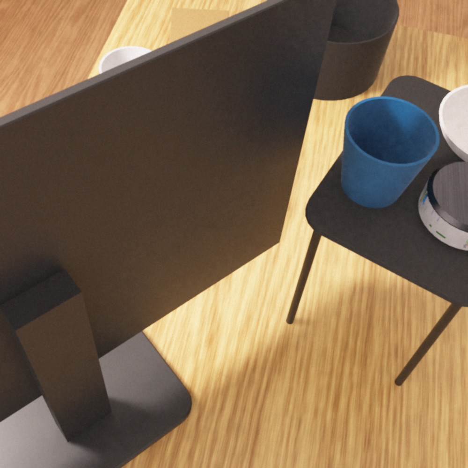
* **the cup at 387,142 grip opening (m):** 0.08
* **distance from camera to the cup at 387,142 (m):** 0.62
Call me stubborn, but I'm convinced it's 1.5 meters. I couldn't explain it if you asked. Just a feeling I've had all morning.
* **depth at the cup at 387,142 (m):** 0.62
